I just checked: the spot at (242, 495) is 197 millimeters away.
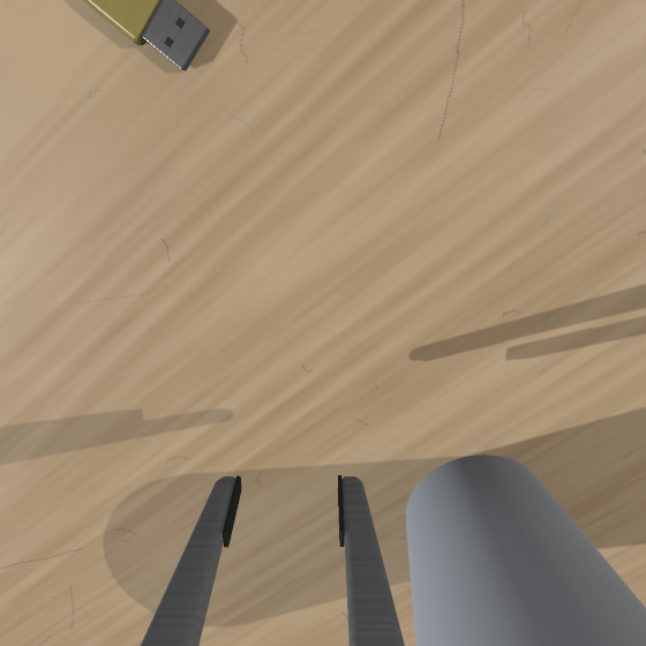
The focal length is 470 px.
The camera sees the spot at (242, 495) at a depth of 197 millimeters.
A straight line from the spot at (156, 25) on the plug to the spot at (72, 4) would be 26 millimeters long.
